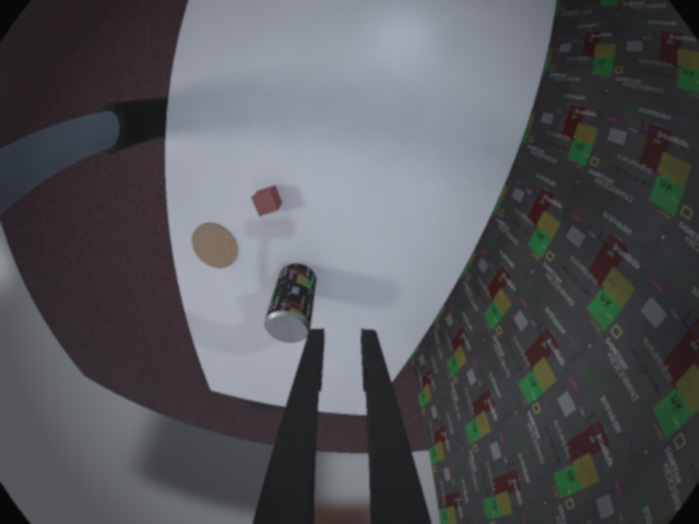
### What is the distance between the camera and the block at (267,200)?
33.1 cm

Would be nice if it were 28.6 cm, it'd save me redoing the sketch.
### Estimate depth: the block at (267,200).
33.1 cm

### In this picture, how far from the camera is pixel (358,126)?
30.7 cm

